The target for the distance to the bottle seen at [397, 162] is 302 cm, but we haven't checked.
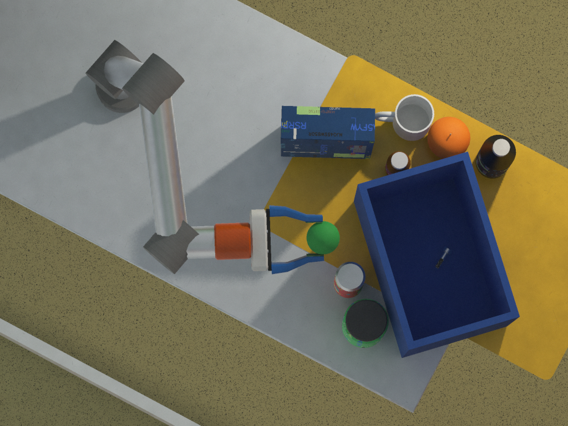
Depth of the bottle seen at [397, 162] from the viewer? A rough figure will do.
386 cm
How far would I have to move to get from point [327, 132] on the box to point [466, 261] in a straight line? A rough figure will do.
38 cm
